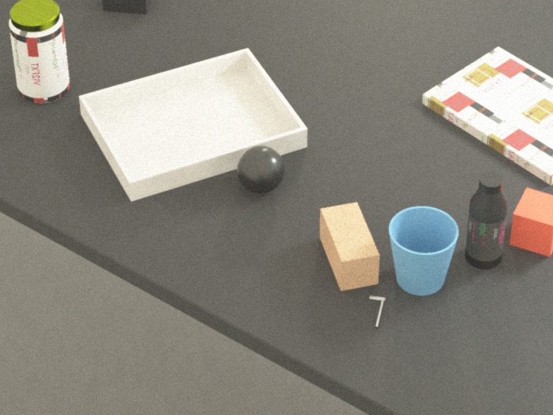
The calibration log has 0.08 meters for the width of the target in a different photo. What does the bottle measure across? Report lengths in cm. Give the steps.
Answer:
Distance from the camera: about 212.3 cm
Edge pixels: (469, 218), (505, 222)
Size in the image = sqrt((505 - 469)^2 + (222 - 218)^2) = 36 px
Focal length: about 1640 px
Physical size = distance from the camera * size in the image / focal length = 212.3 * 36 / 1640 = 4.7 cm
